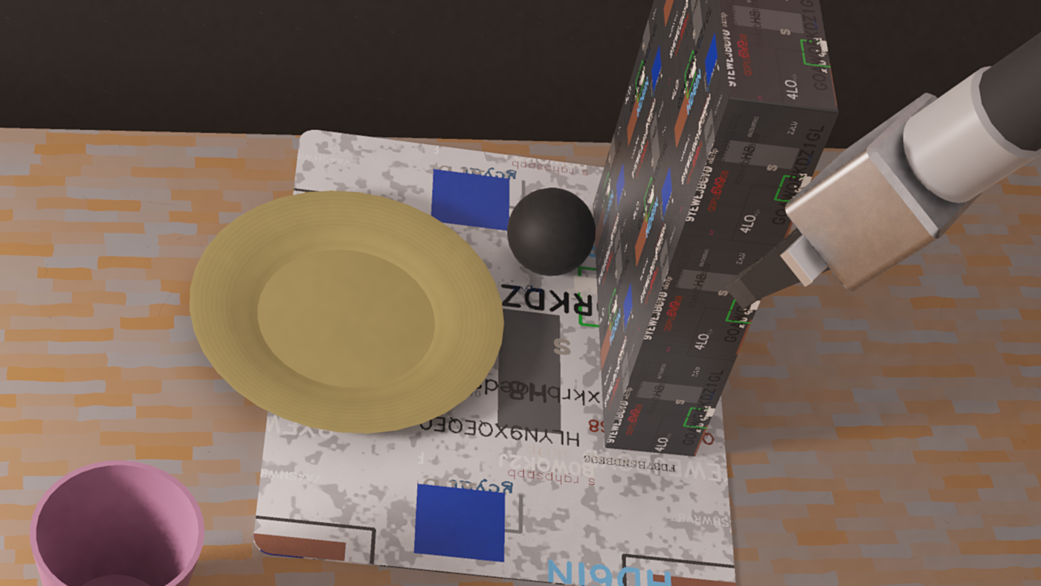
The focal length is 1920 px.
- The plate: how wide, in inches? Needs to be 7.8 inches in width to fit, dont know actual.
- 7.5 inches
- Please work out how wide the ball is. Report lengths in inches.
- 2.2 inches
